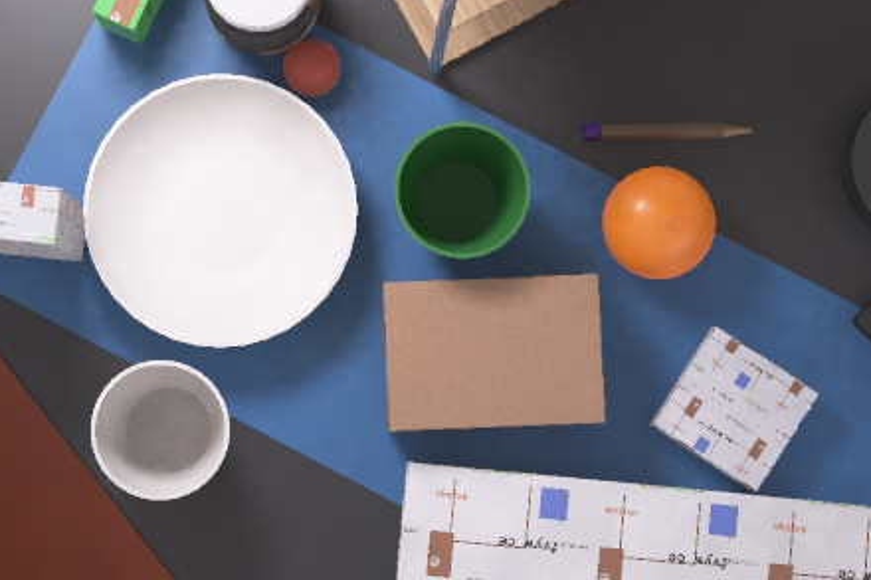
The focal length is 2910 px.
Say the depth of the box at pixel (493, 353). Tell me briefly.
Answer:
About 1.92m.
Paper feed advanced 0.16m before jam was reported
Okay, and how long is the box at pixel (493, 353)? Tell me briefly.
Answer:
I'd say 0.14m.
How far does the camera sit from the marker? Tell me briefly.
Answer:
2m.
